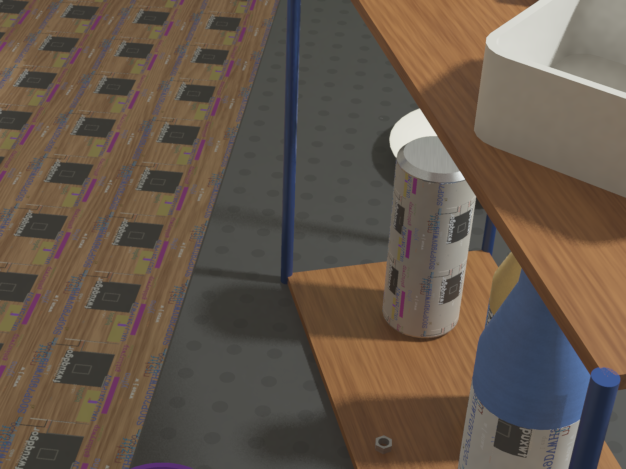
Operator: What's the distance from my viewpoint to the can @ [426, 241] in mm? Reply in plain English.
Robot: I'd say 719 millimetres.
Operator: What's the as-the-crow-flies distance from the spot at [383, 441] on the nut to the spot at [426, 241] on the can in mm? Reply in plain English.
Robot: Looks like 129 millimetres.
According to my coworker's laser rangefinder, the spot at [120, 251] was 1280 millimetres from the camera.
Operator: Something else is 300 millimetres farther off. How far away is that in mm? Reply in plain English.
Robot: It works out to 1580 millimetres.
